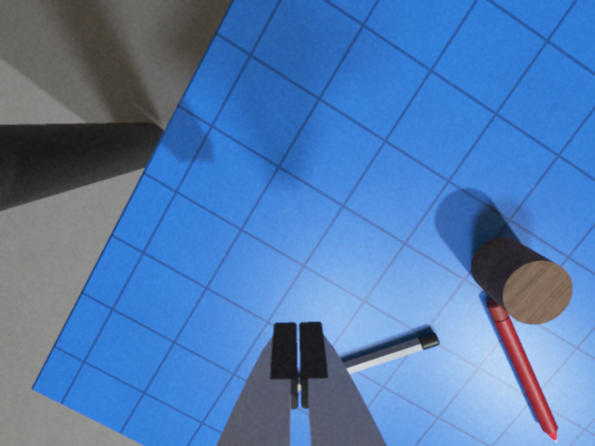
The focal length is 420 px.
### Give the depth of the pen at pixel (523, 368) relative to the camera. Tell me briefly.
Roughly 26 cm.

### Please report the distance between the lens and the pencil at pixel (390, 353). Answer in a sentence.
It's 26 cm away.

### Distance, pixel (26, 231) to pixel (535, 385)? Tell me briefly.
Around 101 cm.

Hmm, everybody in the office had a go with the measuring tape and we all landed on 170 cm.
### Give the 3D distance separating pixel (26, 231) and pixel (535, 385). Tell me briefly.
Using the given value, 170 cm.

